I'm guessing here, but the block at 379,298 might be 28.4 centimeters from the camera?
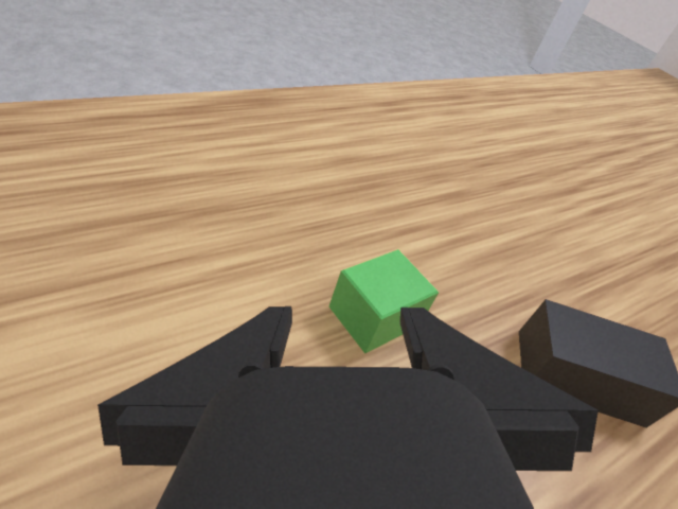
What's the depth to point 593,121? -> 41.9 centimeters.
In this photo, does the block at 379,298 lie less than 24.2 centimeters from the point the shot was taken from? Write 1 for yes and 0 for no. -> 1
